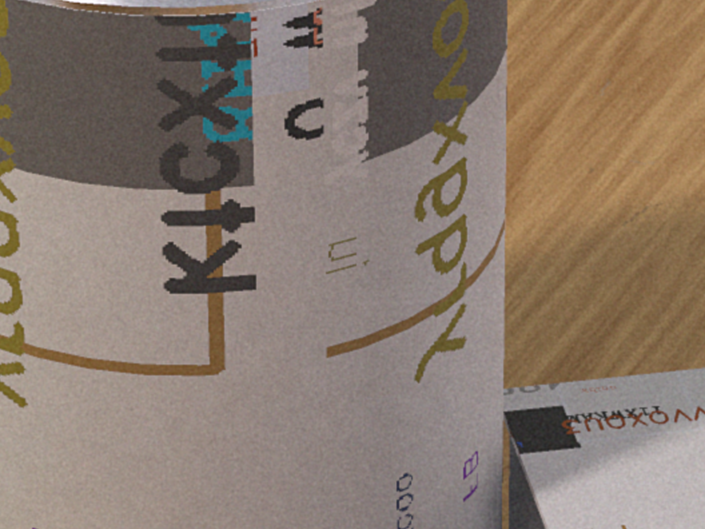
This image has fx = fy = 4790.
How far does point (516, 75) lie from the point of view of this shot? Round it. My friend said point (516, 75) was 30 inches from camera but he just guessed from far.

29 inches

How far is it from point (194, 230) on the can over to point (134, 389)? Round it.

1 inch

